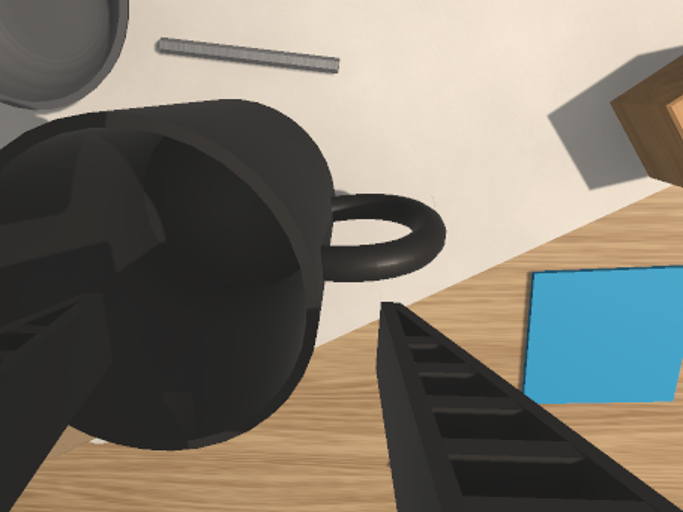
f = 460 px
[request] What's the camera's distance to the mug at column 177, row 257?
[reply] 21.1 centimeters
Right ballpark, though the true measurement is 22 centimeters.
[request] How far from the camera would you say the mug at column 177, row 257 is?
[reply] 22 centimeters
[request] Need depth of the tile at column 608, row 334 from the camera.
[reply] 23.1 centimeters
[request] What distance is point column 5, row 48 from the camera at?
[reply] 18.7 centimeters
